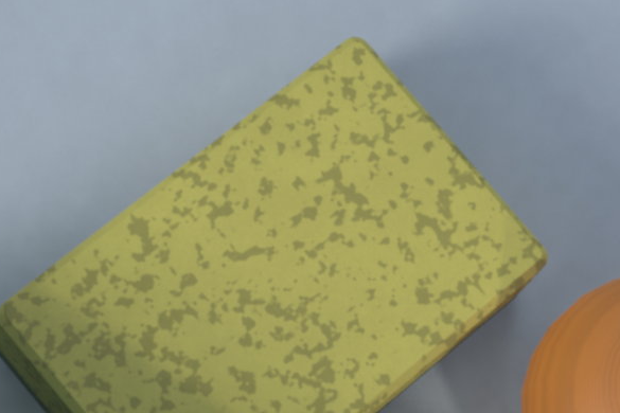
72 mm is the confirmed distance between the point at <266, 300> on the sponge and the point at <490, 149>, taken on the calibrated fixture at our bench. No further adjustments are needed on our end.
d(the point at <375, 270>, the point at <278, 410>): 34 mm
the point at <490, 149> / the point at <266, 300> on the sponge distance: 72 mm
